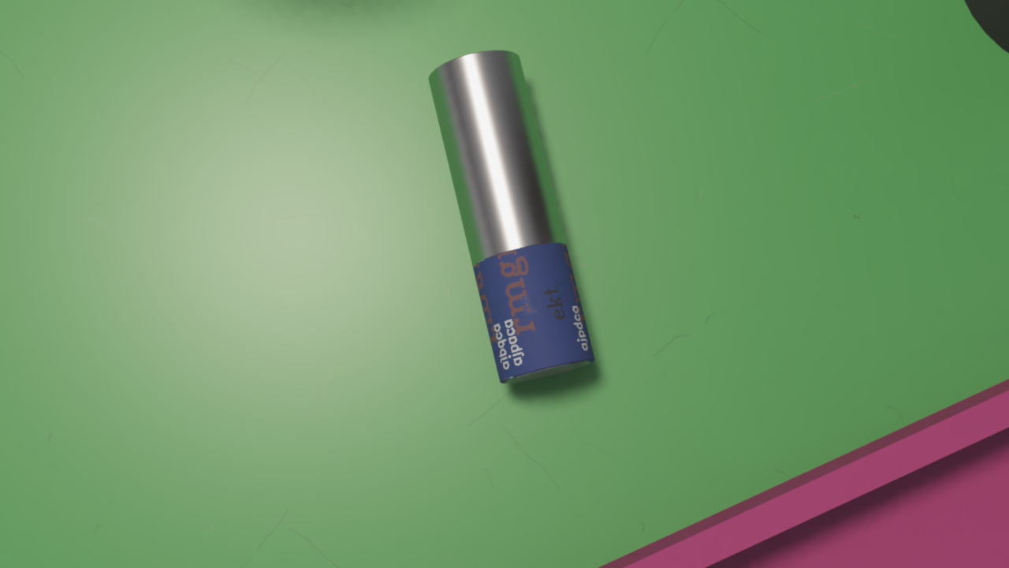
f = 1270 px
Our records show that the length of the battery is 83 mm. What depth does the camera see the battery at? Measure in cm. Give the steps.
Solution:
Physical size = 8.3 cm (from the question)
Endpoints: (469, 54), (548, 375)
Apparent size = sqrt((548 - 469)**2 + (375 - 54)**2) = 331 px
Distance = focal length * physical size / apparent size = 1270 * 8.3 / 331 = 31.8 cm
